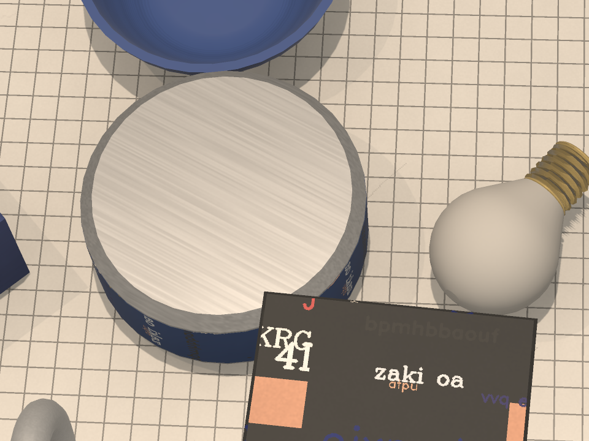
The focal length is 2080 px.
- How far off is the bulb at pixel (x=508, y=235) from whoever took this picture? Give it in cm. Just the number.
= 59.8
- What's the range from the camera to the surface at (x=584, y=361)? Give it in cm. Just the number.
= 62.2
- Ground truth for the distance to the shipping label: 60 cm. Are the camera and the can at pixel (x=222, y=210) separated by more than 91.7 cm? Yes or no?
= no
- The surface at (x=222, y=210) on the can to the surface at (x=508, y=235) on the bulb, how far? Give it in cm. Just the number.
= 8.4
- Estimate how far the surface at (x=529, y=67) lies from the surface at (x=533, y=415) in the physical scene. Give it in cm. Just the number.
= 11.6
